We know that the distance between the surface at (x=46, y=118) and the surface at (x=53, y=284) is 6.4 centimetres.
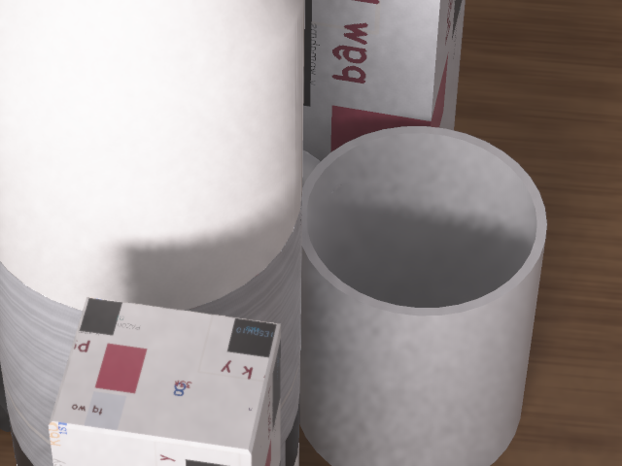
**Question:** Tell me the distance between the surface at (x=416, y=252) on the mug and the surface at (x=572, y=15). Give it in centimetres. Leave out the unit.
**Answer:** 16.7

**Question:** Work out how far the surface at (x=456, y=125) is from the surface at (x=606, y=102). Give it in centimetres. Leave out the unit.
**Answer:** 5.9

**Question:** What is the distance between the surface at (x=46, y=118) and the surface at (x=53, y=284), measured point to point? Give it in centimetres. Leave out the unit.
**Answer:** 6.4

